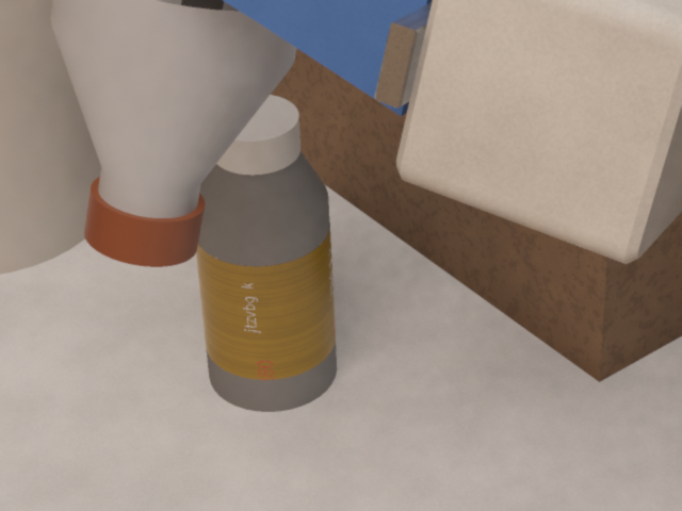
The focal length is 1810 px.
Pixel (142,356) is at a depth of 67 cm.
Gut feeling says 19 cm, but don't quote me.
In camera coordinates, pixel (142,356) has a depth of 67 cm.
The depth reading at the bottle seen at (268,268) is 61 cm.
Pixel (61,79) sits 67 cm from the camera.
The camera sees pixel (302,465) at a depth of 62 cm.
